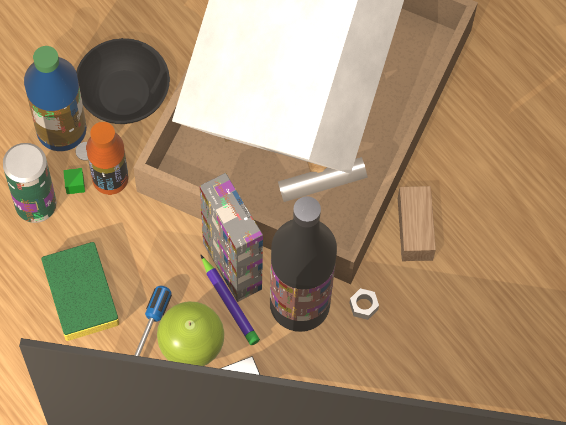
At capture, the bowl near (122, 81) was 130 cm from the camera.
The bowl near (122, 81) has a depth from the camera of 130 cm.
